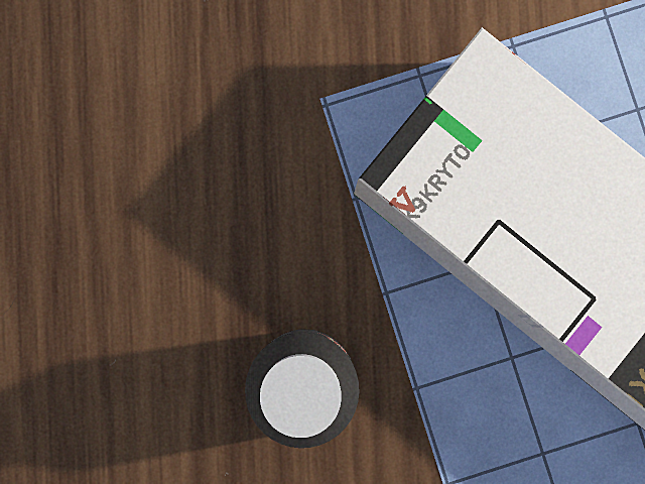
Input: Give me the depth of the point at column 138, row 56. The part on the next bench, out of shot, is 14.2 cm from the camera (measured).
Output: 50.2 cm
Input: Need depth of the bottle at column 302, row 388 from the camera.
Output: 40.3 cm
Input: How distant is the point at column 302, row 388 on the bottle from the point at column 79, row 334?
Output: 13.9 cm
